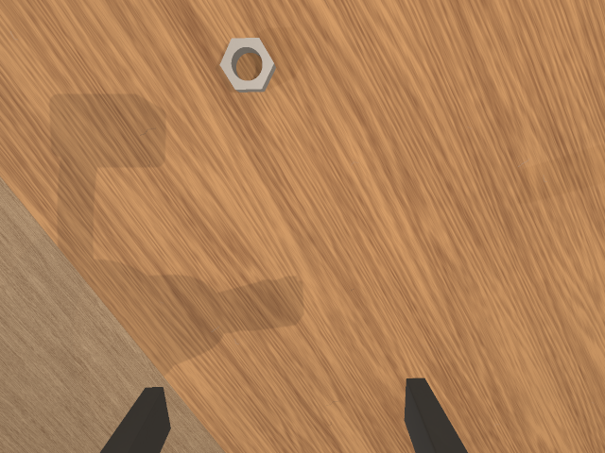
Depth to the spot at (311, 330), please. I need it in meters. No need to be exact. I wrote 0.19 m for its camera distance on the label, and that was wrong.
0.24 m
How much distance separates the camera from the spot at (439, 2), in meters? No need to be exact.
0.19 m
